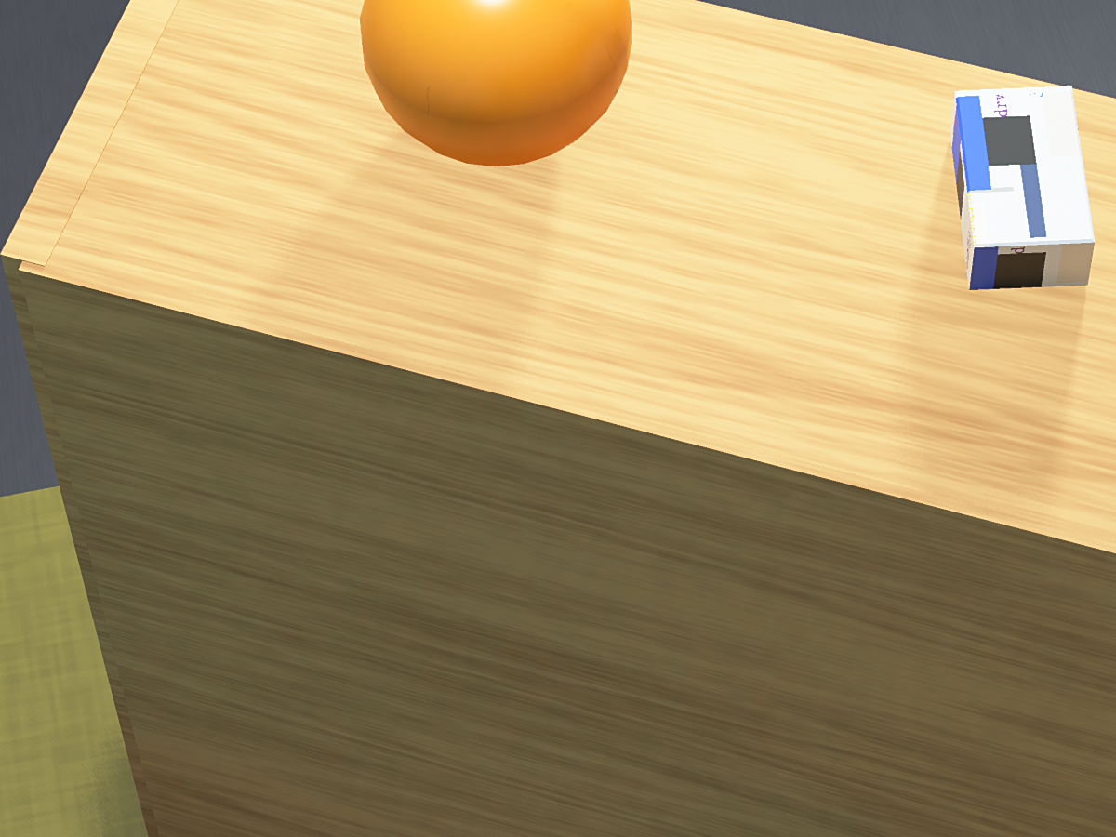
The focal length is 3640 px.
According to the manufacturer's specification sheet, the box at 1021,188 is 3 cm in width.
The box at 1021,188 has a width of 3 cm.
